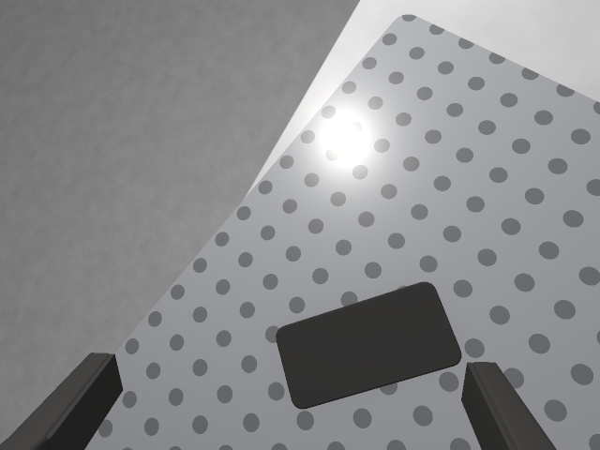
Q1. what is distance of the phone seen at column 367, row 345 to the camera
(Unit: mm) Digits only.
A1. 327

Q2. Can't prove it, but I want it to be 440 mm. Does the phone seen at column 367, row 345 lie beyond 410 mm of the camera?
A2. no

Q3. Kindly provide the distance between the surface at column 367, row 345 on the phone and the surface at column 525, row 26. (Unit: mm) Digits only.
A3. 341

